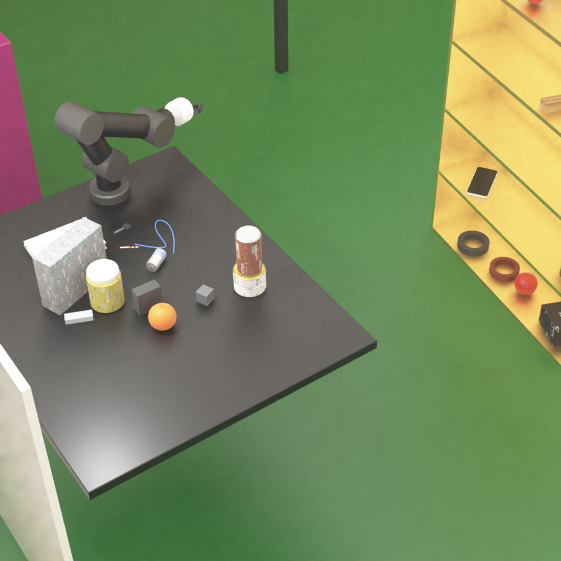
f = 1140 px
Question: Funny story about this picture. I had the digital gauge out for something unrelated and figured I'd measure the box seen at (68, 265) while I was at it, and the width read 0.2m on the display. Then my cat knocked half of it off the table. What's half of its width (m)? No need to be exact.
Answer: It works out to 0.1m.

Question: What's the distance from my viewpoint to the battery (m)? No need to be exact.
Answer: Depth: 2.9m.

